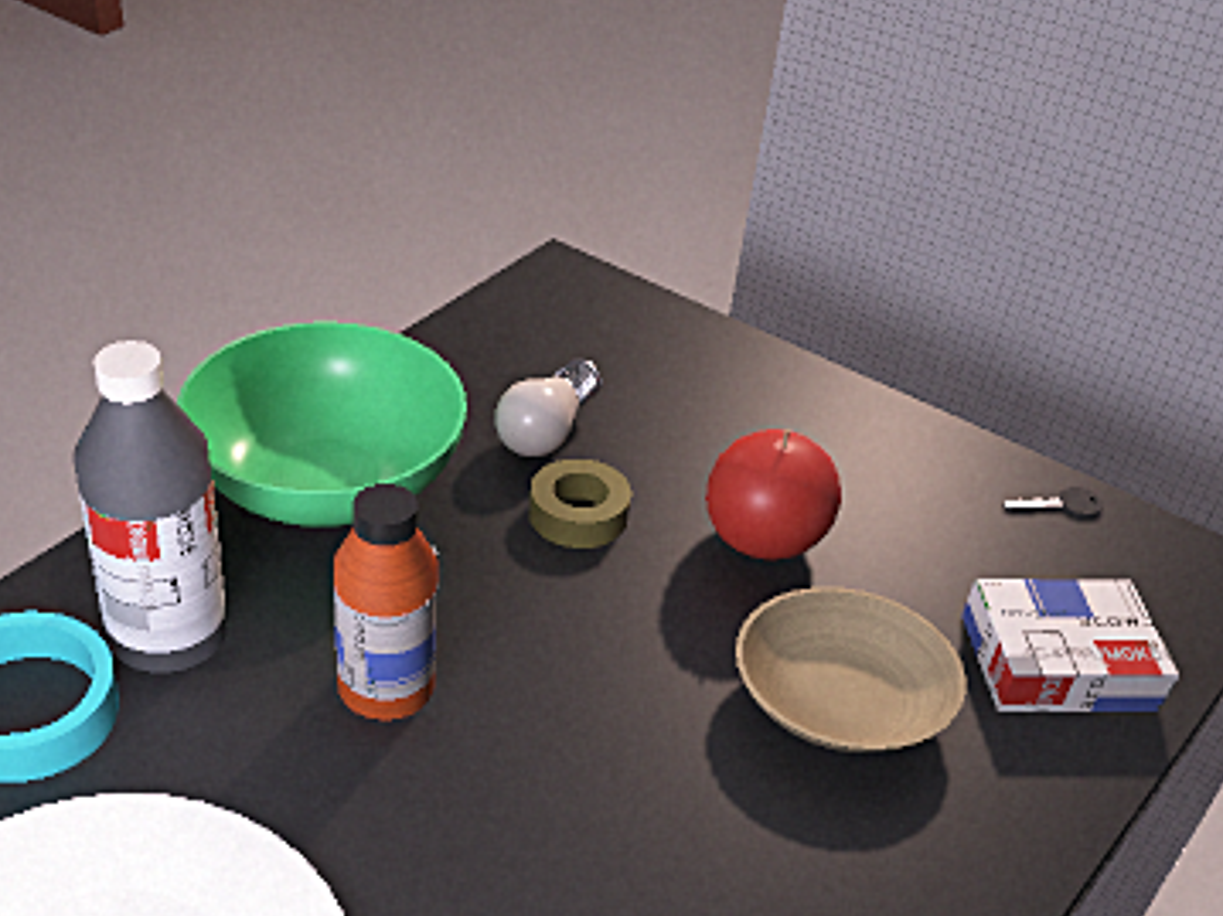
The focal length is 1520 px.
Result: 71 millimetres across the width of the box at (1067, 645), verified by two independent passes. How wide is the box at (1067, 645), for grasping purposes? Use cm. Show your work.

True size = 7.1 cm (from the question)
Answer: 7.1 cm
